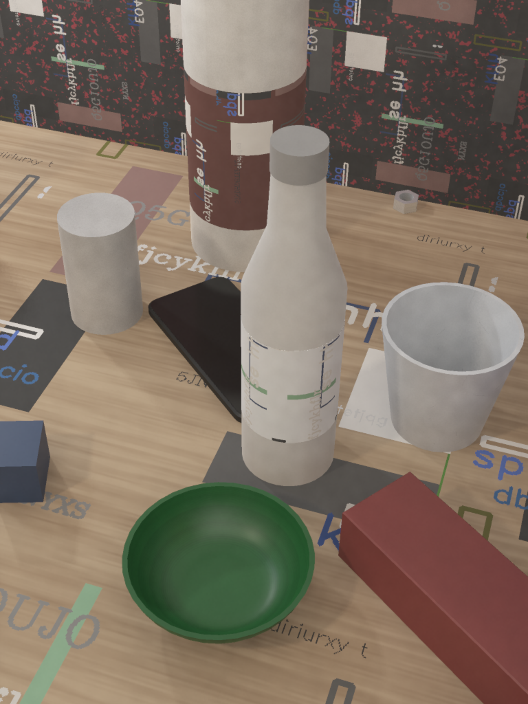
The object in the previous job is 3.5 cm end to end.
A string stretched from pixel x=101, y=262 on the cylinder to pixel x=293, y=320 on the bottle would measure 20.4 cm.
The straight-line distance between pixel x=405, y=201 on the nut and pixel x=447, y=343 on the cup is 21.1 cm.
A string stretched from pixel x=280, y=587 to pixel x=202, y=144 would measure 33.2 cm.
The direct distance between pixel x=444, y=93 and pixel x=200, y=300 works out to 38.2 cm.
